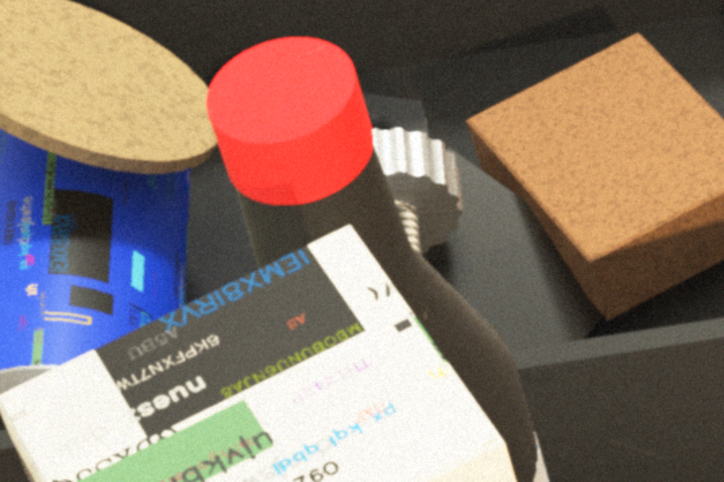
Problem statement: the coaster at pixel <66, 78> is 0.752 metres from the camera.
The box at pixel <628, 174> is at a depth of 0.747 metres.
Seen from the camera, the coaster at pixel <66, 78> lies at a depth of 0.752 metres.
